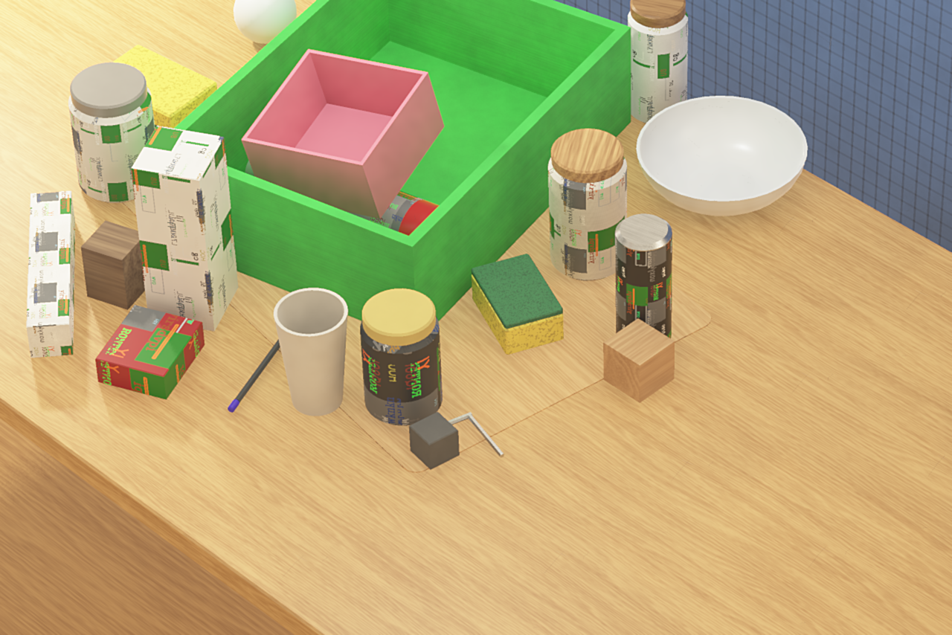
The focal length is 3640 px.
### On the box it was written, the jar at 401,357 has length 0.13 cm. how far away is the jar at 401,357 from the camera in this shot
roughly 3.33 metres

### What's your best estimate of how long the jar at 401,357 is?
That 0.13 cm doesn't fit this picture. I'd estimate 0.13 metres.

